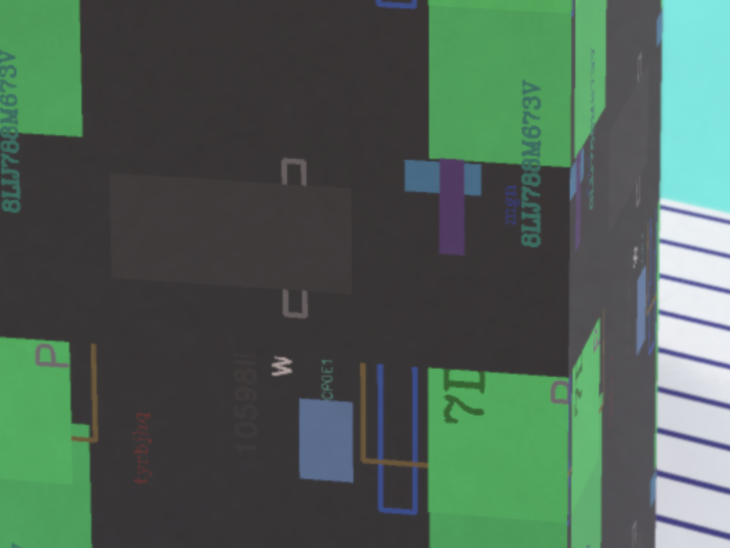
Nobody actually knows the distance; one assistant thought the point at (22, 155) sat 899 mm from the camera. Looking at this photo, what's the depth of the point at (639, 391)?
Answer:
Around 664 mm.
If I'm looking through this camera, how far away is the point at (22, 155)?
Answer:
That's 616 mm.
